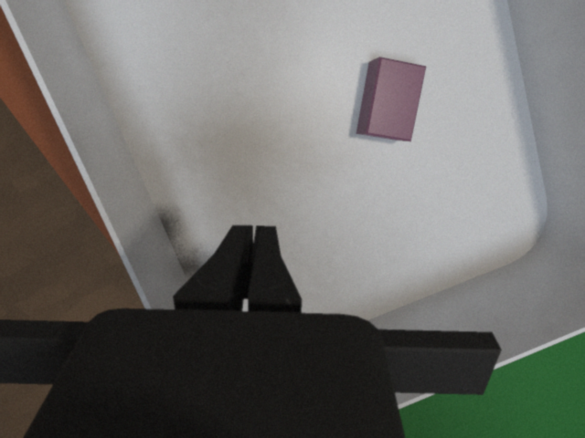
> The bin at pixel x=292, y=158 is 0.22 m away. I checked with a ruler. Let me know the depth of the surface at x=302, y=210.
~0.226 m
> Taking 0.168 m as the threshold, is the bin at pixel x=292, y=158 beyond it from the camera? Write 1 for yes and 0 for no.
1
